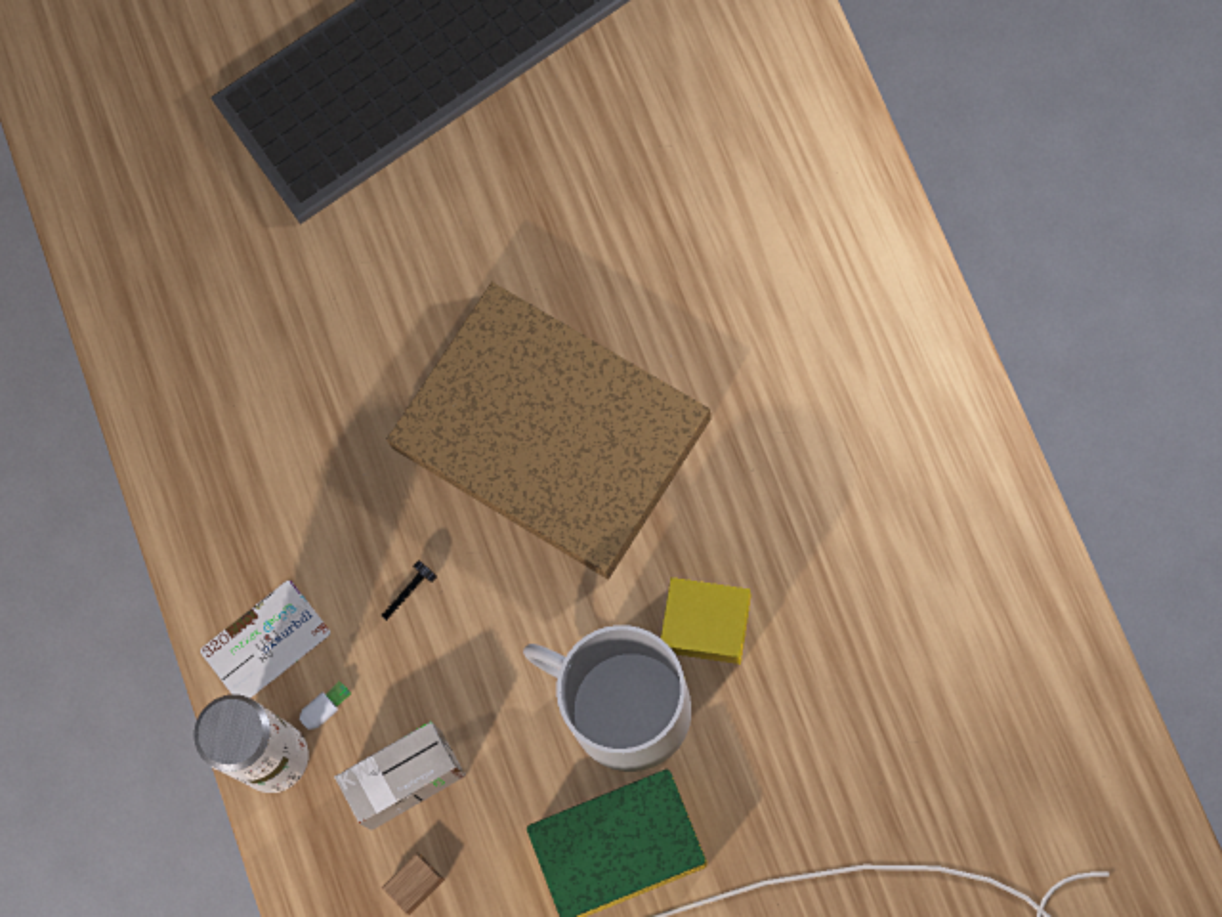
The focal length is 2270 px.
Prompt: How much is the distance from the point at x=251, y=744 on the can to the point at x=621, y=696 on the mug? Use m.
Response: 0.28 meters

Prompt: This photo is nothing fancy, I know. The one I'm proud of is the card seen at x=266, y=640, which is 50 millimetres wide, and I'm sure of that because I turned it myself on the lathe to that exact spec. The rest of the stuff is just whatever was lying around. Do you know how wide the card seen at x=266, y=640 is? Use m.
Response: 0.05 meters

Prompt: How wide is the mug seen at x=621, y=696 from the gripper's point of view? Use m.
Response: 0.09 meters

